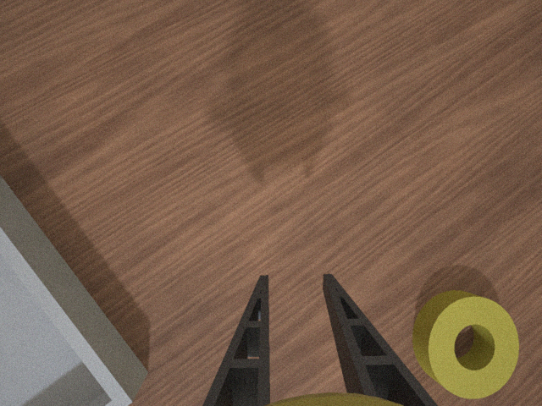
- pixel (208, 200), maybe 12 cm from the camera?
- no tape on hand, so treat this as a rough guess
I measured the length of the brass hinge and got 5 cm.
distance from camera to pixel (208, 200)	22 cm
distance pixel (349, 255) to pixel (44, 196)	21 cm
